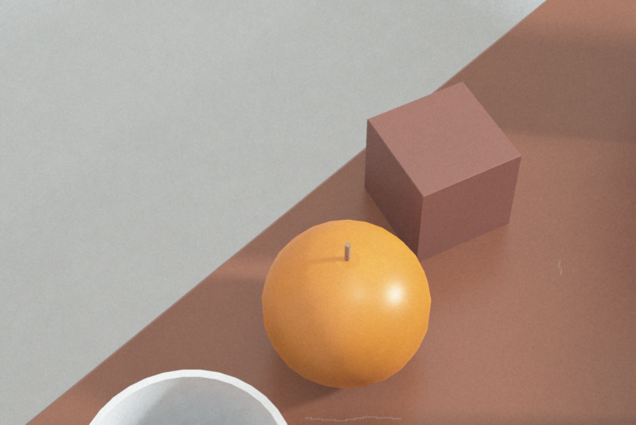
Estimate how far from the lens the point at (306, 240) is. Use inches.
Roughly 22 inches.

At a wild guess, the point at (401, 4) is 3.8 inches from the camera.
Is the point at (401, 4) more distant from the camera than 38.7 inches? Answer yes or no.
Yes.

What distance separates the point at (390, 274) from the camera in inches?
Roughly 21.5 inches.

